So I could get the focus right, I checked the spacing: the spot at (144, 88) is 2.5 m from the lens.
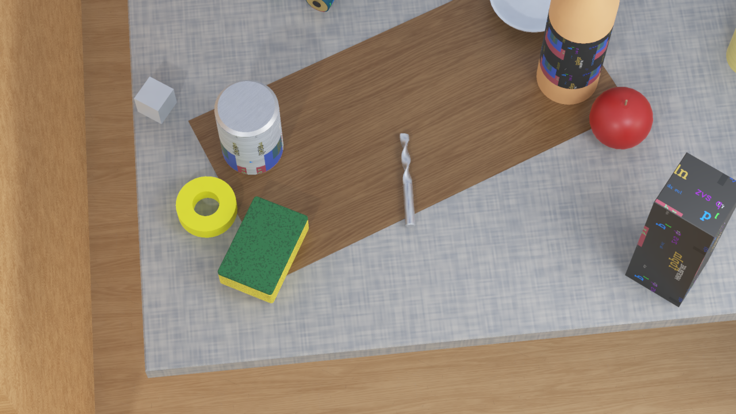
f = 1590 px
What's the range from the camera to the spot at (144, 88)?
2.5 m from the camera.

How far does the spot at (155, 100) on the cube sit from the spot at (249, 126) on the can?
It comes to 0.21 m.

